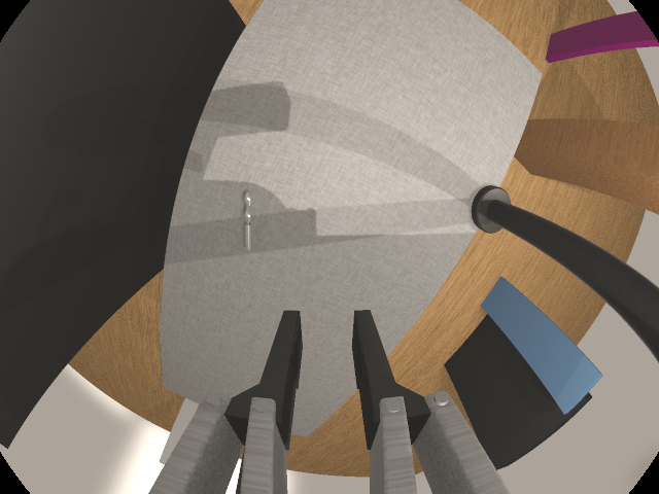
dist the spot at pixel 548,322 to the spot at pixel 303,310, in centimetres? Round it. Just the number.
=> 149
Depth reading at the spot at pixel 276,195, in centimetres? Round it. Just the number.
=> 38
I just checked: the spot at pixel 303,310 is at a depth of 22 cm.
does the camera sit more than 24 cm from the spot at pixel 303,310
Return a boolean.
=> false
